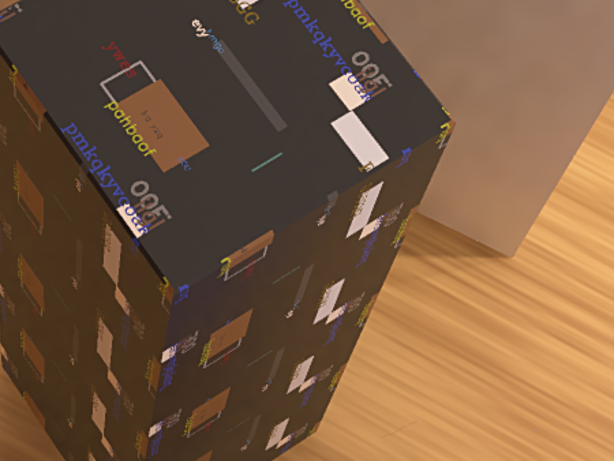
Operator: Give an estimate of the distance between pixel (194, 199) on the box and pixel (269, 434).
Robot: ~17.2 cm
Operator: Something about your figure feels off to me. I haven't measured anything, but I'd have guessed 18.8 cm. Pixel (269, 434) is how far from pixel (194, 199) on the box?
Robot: ~17.2 cm
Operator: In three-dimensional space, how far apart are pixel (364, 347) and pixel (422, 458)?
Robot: ~3.8 cm
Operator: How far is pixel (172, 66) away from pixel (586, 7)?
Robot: ~13.4 cm
